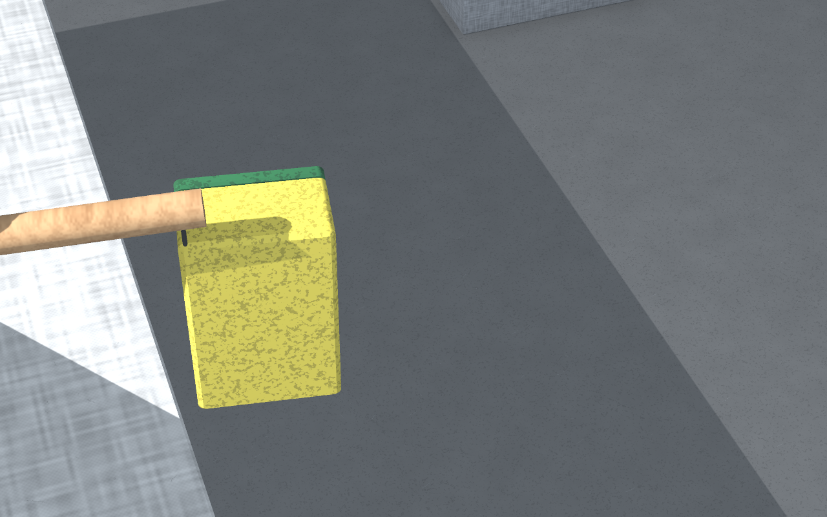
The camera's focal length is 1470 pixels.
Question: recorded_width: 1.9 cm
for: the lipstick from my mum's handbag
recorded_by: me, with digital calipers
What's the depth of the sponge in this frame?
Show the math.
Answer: Real span: about 5.6 cm
Opposite edges: (183, 295), (337, 277)
Span in pixels = sqrt((337 - 183)^2 + (295 - 277)^2) = 155 px
Depth = focal length * real span / span in pixels = 1470 * 5.6 / 155 = 53.1 cm
